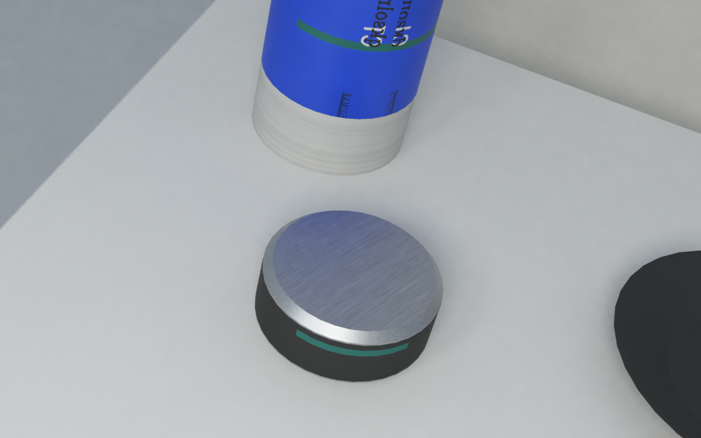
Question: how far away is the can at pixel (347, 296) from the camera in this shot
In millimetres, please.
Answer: Its depth is about 512 mm.

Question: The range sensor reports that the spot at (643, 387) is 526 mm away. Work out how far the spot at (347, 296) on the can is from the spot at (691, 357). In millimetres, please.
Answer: I get 184 mm.

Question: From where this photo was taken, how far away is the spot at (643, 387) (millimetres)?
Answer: Based on your figure, 526 mm.

